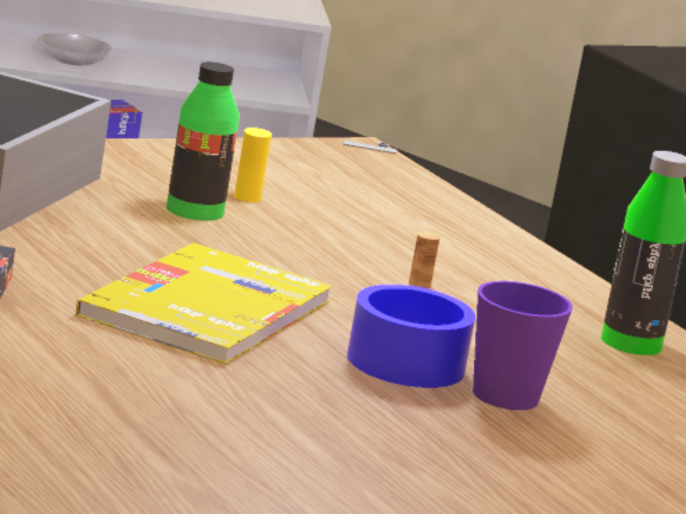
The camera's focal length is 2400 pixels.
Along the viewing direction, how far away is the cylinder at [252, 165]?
Its depth is about 2.18m.

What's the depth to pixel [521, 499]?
Roughly 1.66m.

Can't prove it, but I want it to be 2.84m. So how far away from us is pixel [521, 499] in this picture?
The camera is 1.66m from pixel [521, 499].

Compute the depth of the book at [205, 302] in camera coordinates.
The book at [205, 302] sits about 1.89m away.

